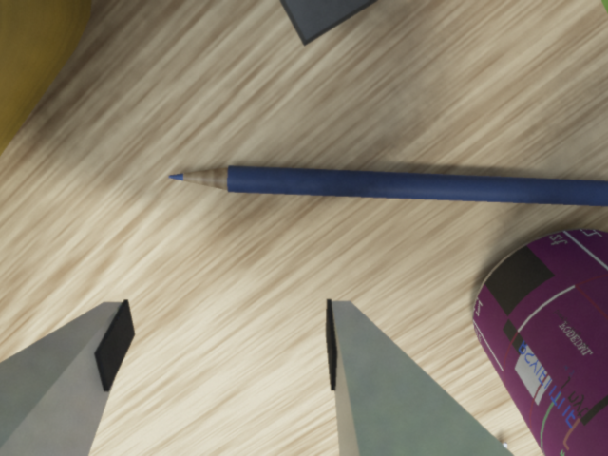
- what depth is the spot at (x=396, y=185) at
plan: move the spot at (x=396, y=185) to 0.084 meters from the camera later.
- 0.123 meters.
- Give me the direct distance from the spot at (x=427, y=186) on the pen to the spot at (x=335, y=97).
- 0.034 meters.
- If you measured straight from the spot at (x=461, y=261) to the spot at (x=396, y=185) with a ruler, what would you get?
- 0.038 meters.
